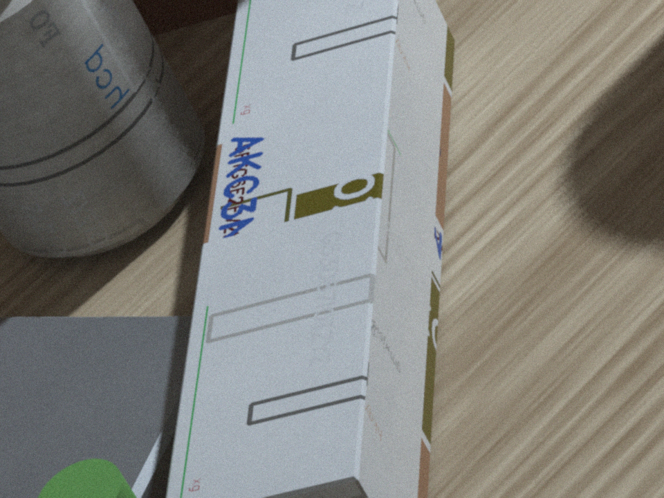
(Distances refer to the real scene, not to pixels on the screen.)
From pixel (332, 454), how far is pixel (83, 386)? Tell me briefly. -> 4 inches
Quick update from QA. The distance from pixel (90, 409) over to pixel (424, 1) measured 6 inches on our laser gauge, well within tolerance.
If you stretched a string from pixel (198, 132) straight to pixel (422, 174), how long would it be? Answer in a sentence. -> I get 4 inches.
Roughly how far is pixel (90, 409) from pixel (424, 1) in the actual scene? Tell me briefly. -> 6 inches, as you mentioned.
